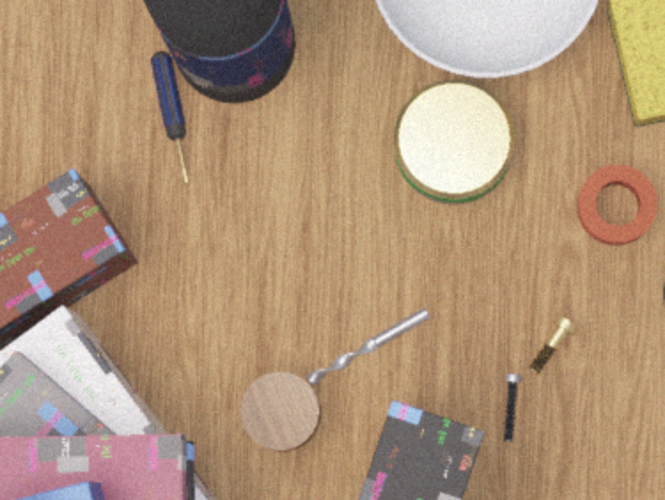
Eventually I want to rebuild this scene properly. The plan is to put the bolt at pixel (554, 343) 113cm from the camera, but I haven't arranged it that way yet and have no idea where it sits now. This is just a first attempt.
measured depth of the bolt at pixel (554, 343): 150cm
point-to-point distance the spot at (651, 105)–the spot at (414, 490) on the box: 34cm
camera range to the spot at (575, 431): 151cm
